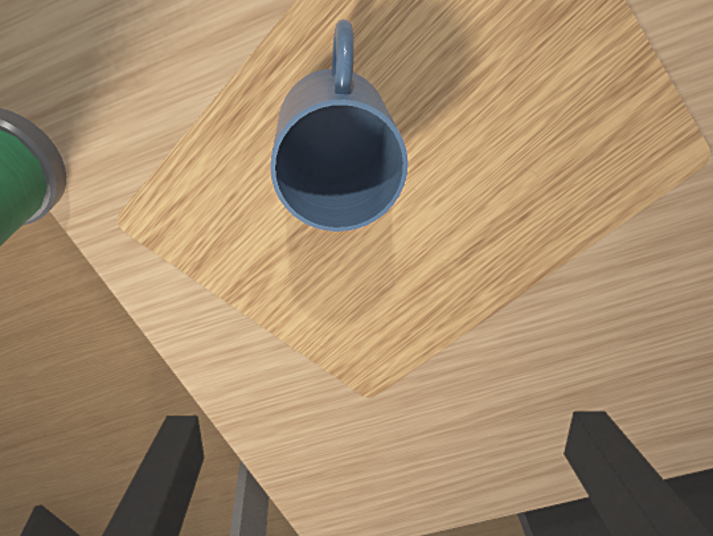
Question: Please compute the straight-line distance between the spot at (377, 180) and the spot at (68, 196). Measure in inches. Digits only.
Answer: 10.1

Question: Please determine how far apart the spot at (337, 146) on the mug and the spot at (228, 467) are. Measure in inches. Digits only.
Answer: 79.3

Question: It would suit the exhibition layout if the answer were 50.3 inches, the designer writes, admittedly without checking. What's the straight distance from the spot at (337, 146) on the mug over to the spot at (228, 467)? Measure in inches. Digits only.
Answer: 79.3

